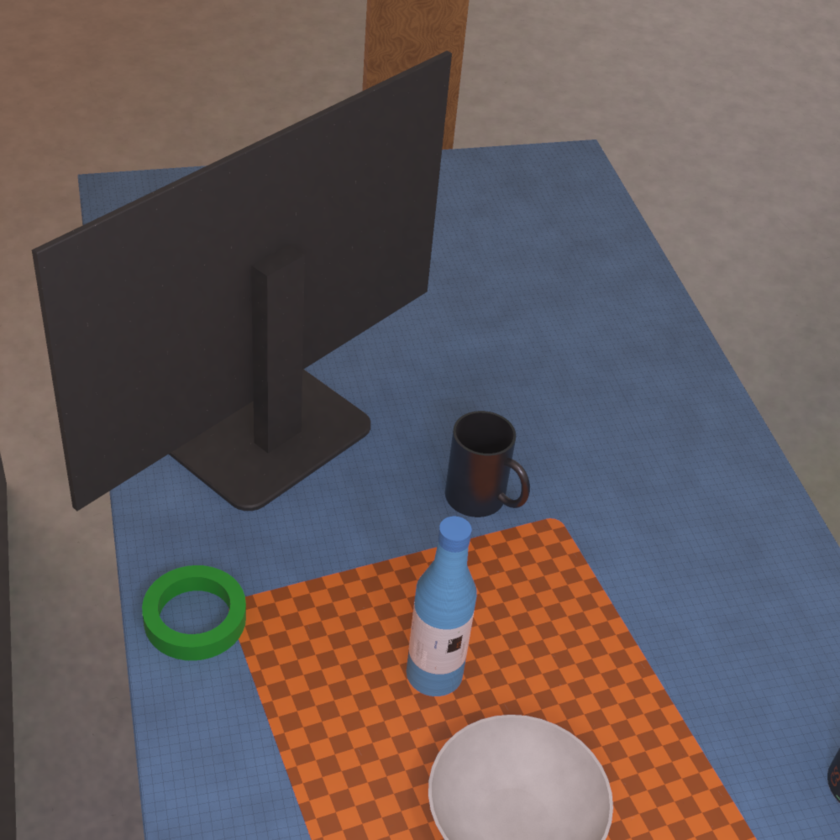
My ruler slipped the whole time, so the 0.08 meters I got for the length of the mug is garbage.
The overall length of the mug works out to 0.12 meters.
